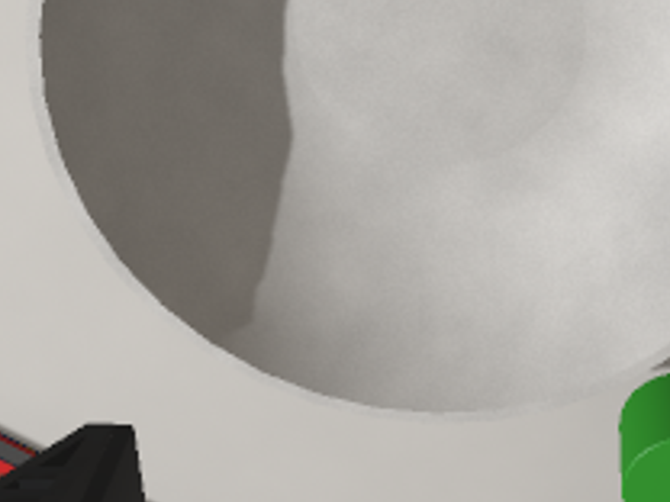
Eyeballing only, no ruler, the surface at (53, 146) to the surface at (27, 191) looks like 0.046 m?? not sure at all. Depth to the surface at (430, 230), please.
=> Along the camera's viewing axis, the surface at (430, 230) is 0.327 m out.
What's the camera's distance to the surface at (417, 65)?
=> Relative to the camera, the surface at (417, 65) sits at a depth of 0.31 m.
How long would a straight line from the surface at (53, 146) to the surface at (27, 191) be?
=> From the surface at (53, 146) to the surface at (27, 191) it is 0.061 m.
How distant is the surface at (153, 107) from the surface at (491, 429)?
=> The distance from the surface at (491, 429) to the surface at (153, 107) is 0.129 m.
